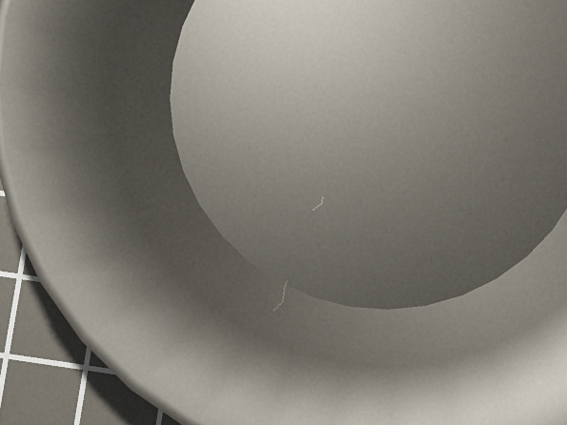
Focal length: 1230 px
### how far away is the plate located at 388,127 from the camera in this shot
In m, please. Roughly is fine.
0.33 metres.

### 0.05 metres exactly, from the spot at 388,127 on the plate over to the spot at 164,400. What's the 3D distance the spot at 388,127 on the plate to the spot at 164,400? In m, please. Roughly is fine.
0.05 metres.

